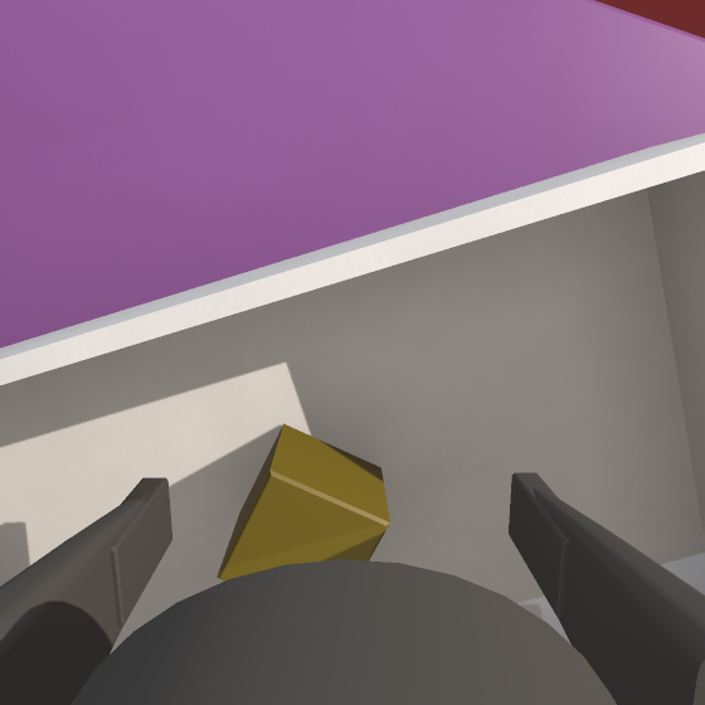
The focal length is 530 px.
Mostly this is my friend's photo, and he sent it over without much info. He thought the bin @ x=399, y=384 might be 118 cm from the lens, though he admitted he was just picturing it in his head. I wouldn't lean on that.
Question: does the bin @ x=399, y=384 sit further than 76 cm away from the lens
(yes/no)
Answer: No

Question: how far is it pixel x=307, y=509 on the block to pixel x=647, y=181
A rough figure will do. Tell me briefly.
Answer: They're about 12 cm apart.

